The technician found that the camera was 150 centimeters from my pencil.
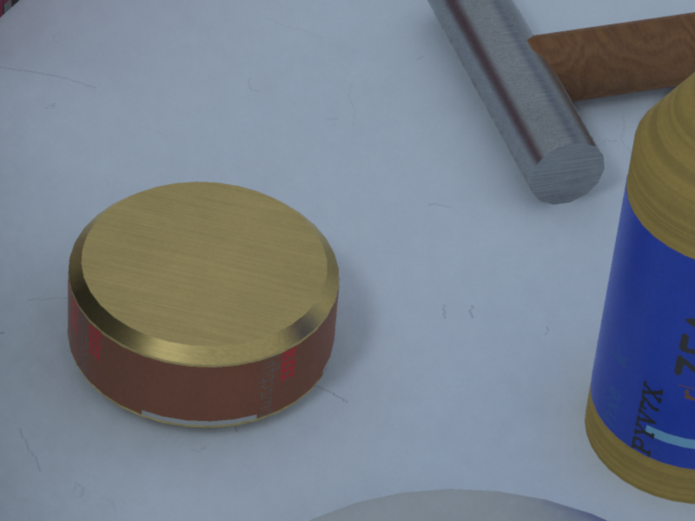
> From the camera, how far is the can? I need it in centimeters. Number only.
92.1
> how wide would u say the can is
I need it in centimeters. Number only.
8.4
